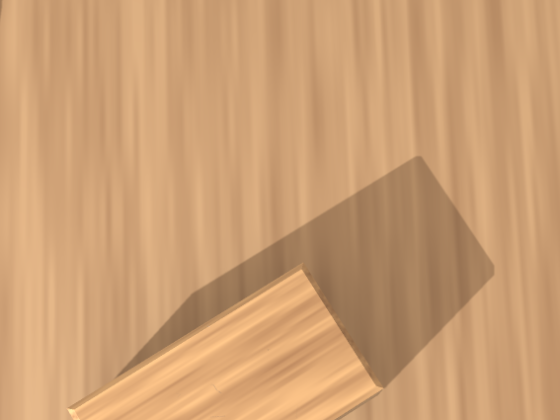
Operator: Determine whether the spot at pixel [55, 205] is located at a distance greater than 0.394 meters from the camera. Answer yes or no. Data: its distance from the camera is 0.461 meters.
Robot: yes
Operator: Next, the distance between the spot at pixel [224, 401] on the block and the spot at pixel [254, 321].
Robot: It comes to 0.028 meters.
